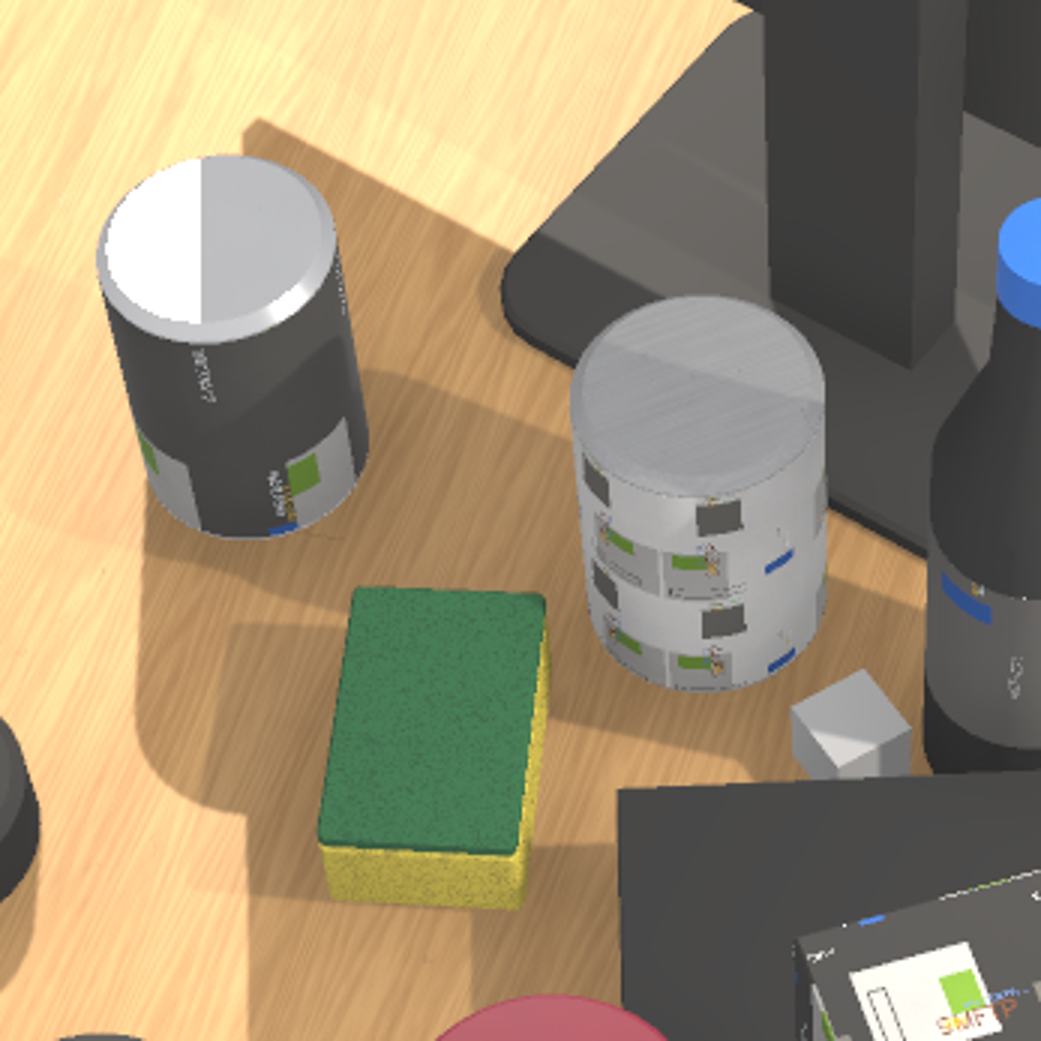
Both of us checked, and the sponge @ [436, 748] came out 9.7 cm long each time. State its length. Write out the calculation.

Real size ≈ 9.7 cm (from the question)
So the length is 9.7 cm.
